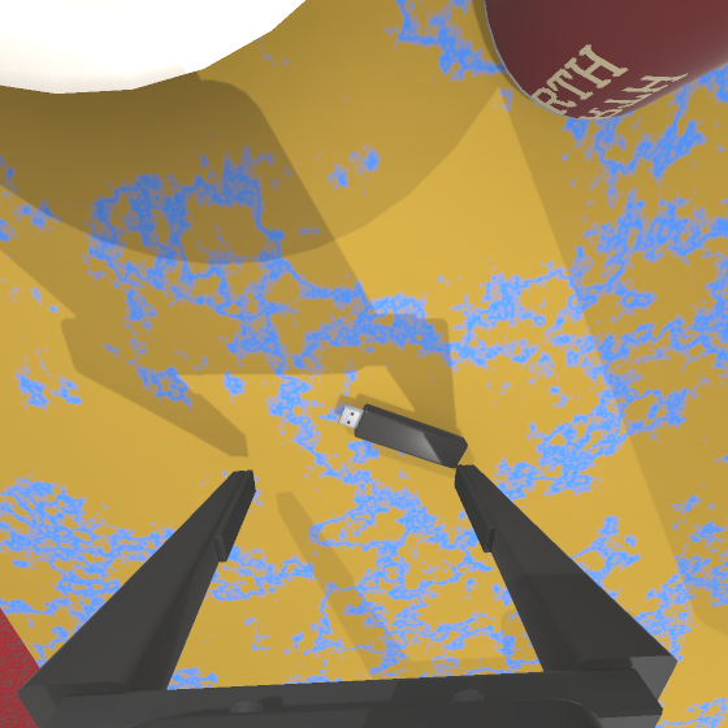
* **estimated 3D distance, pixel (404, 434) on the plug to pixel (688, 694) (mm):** 259
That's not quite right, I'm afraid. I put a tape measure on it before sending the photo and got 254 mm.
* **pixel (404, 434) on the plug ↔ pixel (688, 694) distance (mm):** 254
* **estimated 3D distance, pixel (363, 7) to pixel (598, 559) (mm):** 219
